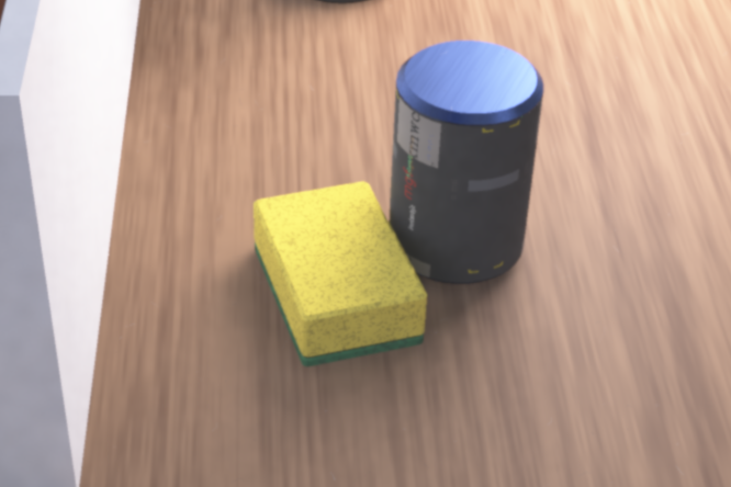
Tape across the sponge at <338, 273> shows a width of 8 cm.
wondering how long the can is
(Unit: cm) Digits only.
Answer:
14.4
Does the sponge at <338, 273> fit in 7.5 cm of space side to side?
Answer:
no
